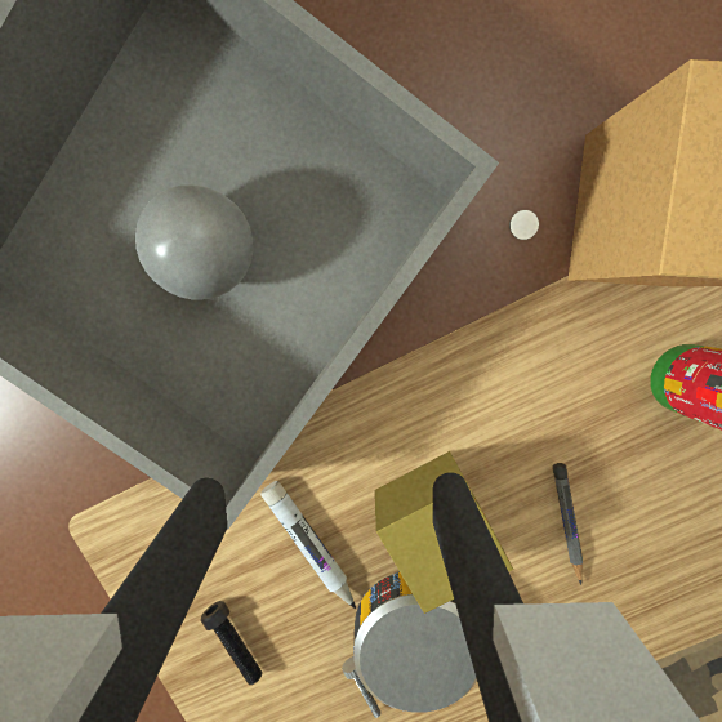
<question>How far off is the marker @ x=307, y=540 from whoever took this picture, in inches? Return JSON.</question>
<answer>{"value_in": 12.4}</answer>
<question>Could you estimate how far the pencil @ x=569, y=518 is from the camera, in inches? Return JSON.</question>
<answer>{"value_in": 12.5}</answer>
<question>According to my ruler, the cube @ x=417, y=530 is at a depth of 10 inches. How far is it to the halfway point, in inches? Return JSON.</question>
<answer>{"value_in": 5}</answer>
